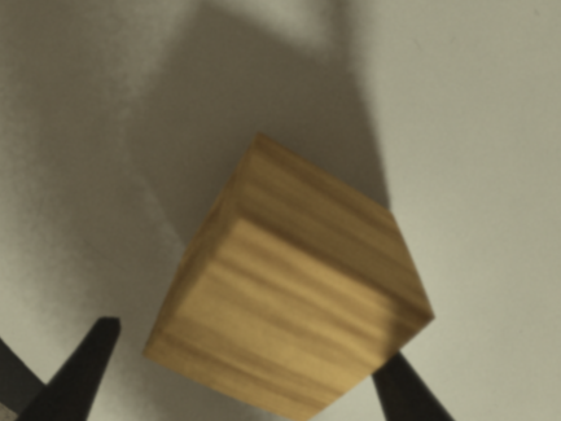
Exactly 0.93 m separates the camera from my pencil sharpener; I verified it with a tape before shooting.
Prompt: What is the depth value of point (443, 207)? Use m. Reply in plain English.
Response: The camera sees point (443, 207) at a depth of 0.11 m.

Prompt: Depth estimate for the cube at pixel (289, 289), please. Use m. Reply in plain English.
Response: Seen from the camera, the cube at pixel (289, 289) lies at a depth of 0.07 m.

